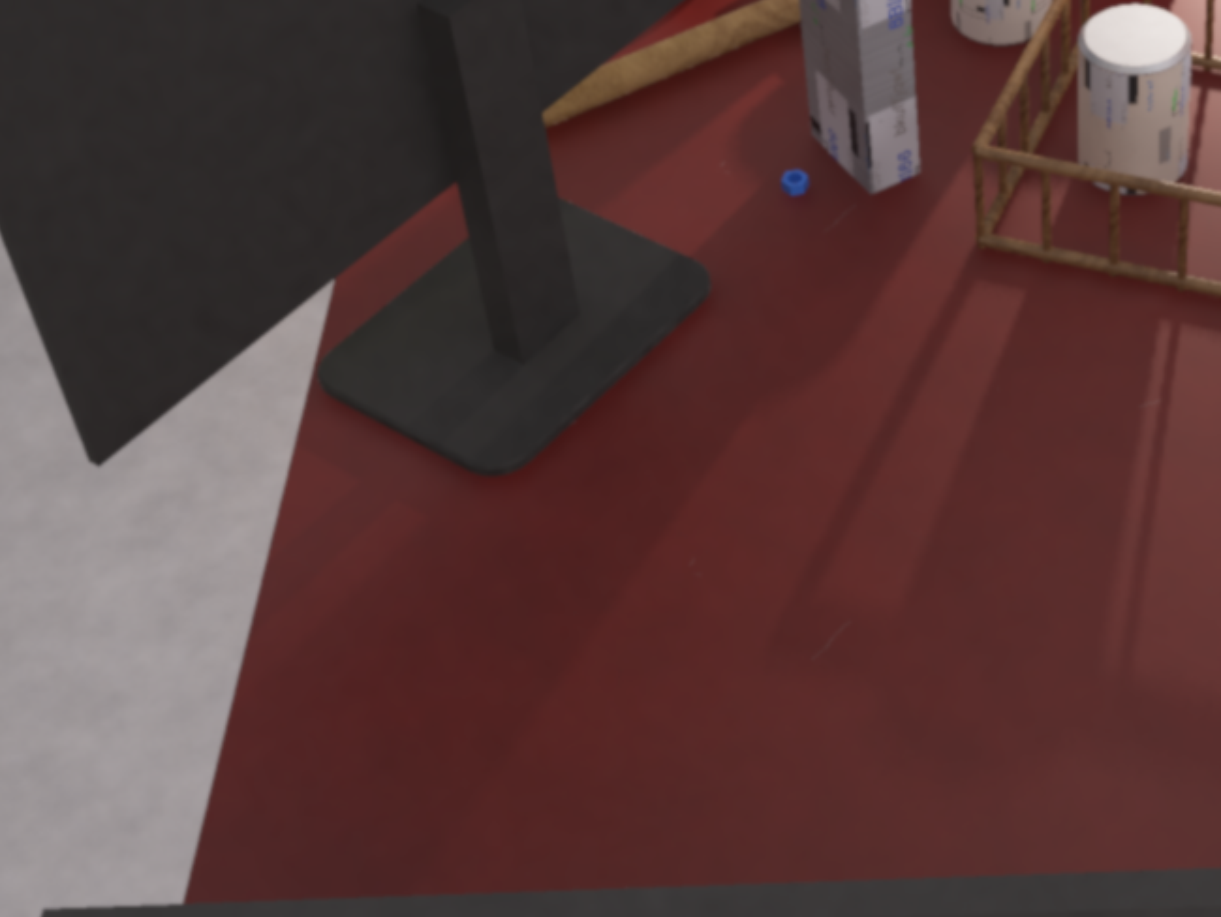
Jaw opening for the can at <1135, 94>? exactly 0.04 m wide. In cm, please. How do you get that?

True size ≈ 4.0 cm (as stated)
No estimate is needed, so the answer is 4.0 cm.
